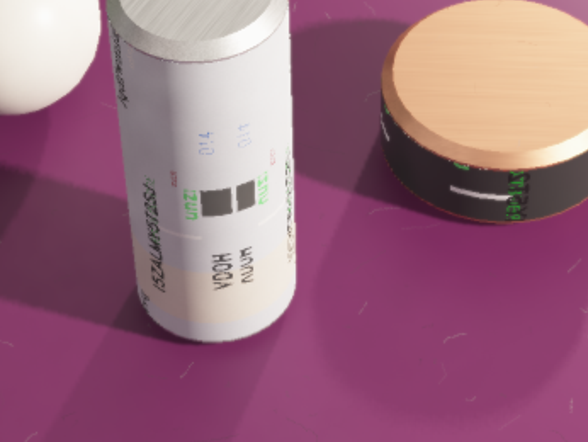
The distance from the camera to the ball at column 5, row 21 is 0.71 m.
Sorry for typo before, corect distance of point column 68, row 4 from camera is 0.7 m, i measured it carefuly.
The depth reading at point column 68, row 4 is 0.7 m.
